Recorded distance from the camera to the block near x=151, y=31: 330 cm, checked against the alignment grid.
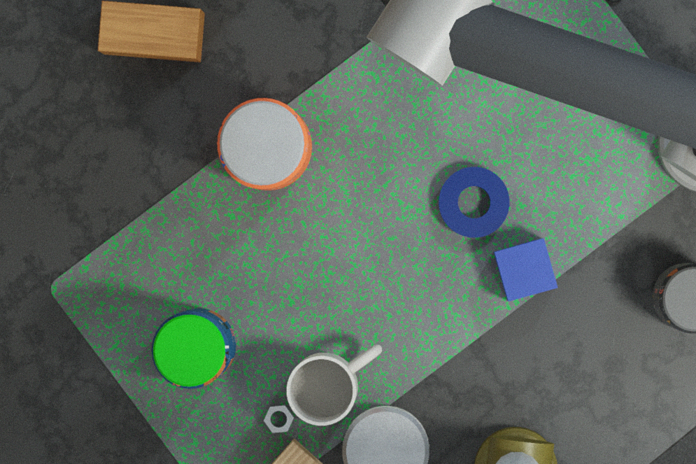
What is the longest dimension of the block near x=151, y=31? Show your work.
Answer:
Depth = 330.0 cm (from the question)
Edges: (99, 27), (202, 35)
Apparent size = sqrt((202 - 99)^2 + (35 - 27)^2) = 103 px
Focal length ≈ 3250 px
Physical size = depth * apparent size / focal length = 330.0 * 103 / 3250 = 10.5 cm
